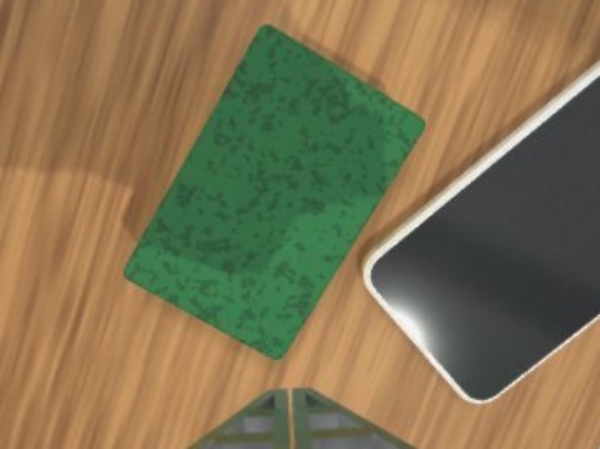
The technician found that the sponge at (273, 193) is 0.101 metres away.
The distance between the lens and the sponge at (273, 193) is 0.101 metres.
